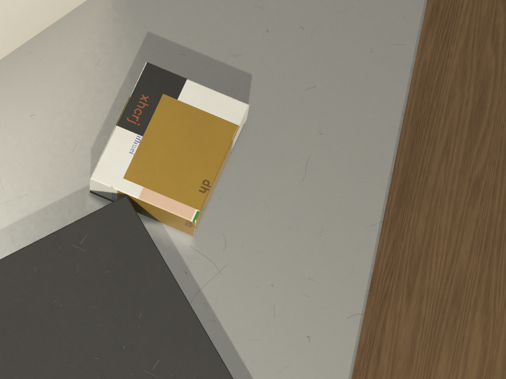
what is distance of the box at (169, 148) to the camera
1.45 metres
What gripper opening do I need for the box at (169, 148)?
0.08 metres
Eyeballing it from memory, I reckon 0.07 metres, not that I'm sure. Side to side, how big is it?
0.08 metres
